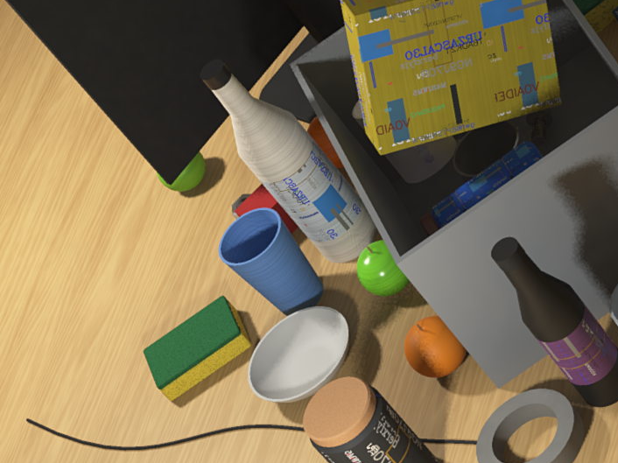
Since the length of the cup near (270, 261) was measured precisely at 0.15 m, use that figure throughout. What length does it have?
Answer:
According to the information above, 0.15 m.
